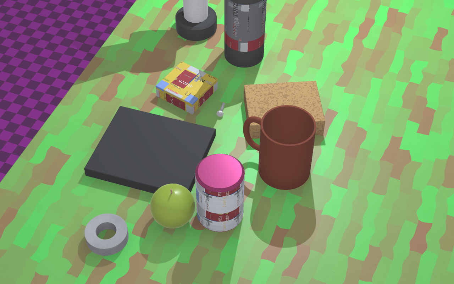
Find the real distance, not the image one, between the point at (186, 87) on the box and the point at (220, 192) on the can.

approx 31.3 cm

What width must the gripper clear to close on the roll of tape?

The roll of tape: about 6.5 cm.

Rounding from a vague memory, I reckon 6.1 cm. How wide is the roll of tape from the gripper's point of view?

Something like 6.5 cm.

